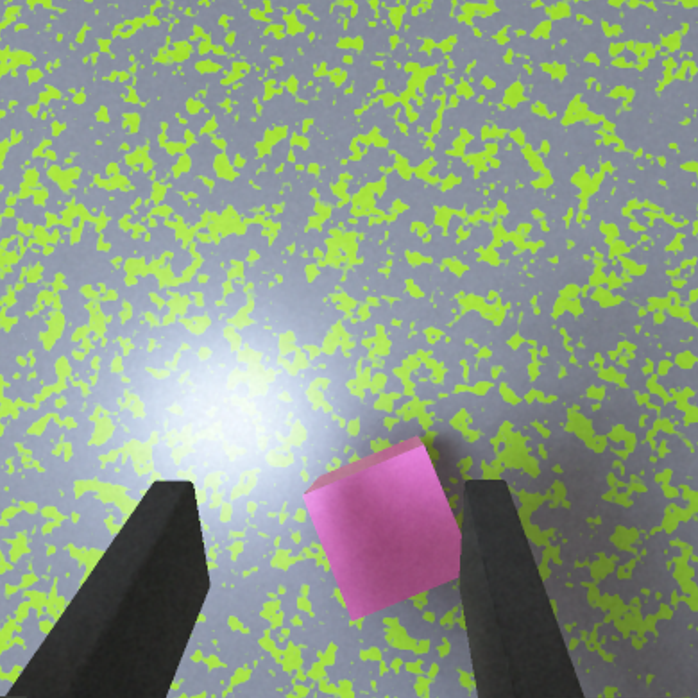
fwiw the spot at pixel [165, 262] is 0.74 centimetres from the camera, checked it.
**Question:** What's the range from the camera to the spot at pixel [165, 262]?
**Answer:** About 20.9 centimetres, going by the photo. Is 0.74 centimetres a typo?

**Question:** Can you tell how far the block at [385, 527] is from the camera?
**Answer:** 15.6 centimetres

